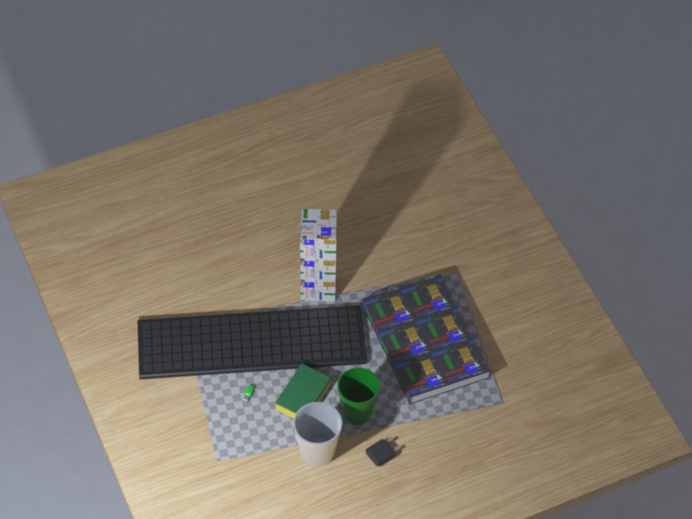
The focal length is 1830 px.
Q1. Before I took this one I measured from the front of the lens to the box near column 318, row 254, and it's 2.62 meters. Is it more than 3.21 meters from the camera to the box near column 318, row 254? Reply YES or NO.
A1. NO

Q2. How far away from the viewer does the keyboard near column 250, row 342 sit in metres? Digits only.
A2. 2.66

